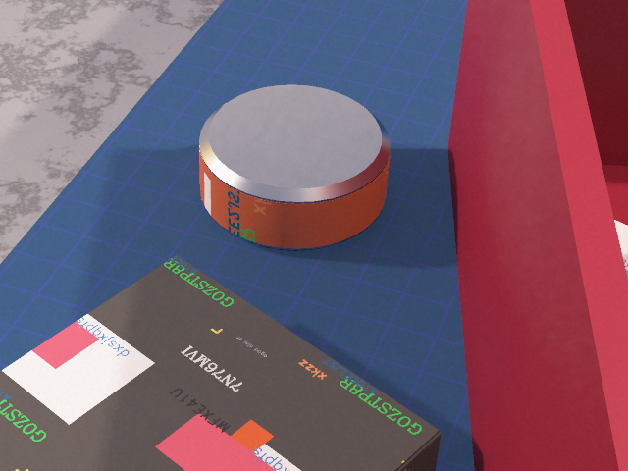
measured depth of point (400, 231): 0.58 m
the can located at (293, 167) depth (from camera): 0.555 m
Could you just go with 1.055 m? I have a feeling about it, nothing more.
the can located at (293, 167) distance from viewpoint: 0.555 m
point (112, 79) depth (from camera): 1.829 m
